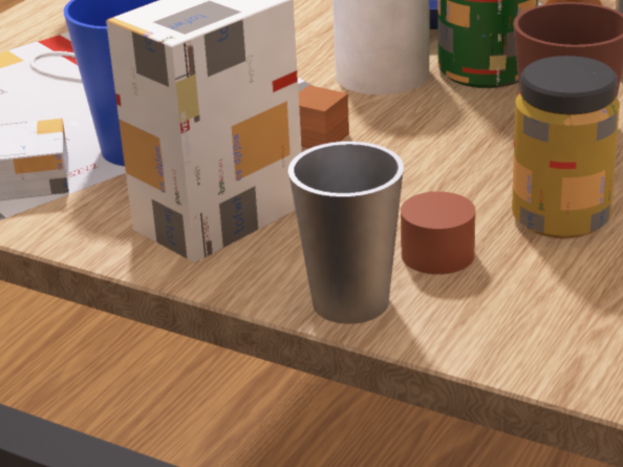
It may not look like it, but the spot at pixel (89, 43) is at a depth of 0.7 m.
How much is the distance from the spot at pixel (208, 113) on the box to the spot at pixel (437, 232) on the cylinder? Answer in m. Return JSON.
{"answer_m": 0.12}
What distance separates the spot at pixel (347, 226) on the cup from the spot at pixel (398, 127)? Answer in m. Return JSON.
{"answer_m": 0.21}
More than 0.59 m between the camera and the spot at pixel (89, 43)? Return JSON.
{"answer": true}
